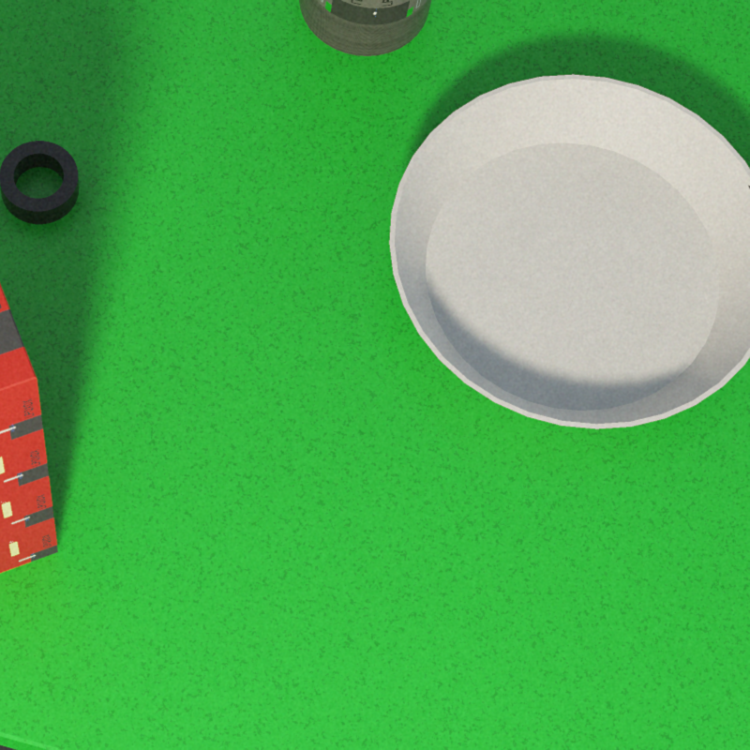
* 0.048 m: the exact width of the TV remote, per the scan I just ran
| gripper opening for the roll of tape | 0.05 m |
